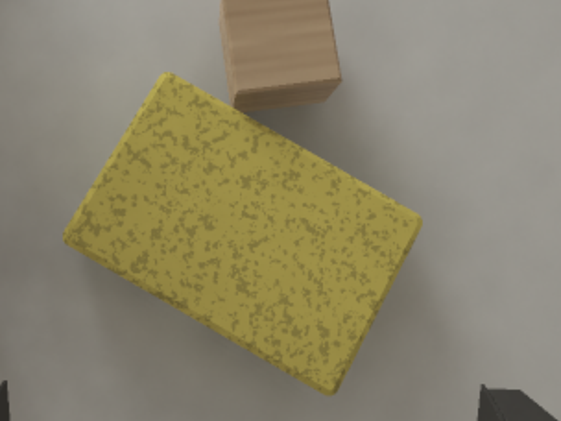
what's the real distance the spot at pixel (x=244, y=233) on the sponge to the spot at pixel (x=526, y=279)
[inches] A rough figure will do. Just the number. 4
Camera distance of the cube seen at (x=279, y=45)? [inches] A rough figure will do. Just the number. 8
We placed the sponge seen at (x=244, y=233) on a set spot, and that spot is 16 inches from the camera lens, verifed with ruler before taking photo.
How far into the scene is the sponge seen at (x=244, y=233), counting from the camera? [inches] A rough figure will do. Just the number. 16
